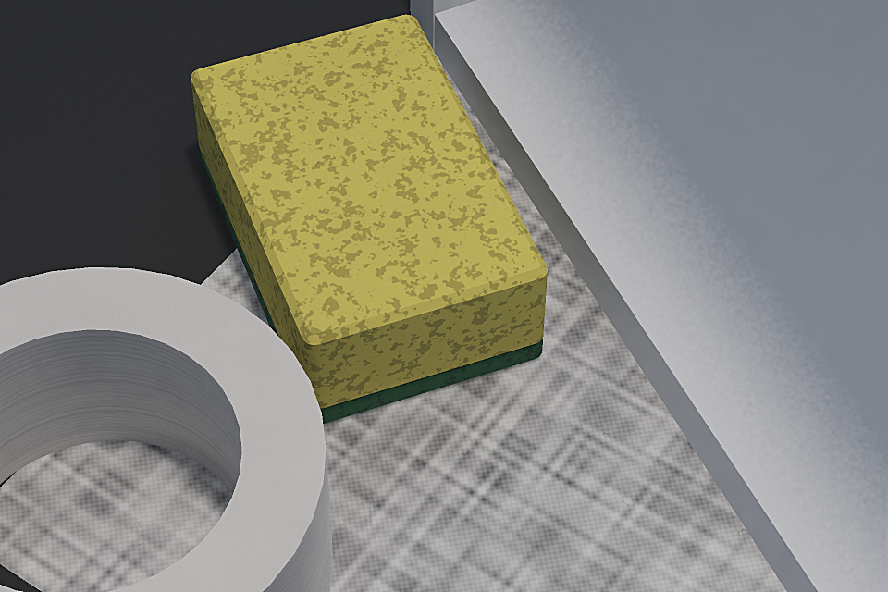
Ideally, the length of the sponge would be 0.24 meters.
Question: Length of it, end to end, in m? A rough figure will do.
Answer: 0.11 meters.

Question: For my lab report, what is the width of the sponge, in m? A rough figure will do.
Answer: 0.07 meters.

